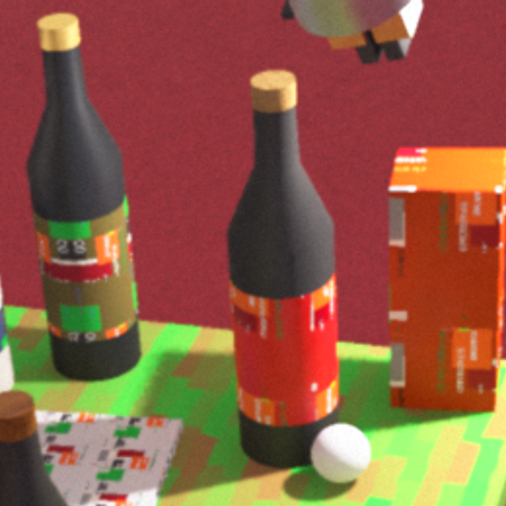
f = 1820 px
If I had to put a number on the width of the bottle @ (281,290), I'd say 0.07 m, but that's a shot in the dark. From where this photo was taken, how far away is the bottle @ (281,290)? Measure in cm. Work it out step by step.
Real size ≈ 7.3 cm
Edges: (231, 272), (334, 266)
Size in pixels = sqrt((334 - 231)^2 + (272 - 266)^2) = 103 px
Distance from the camera = focal length * real size / size in pixels = 1820 * 7.3 / 103 = 129.0 cm
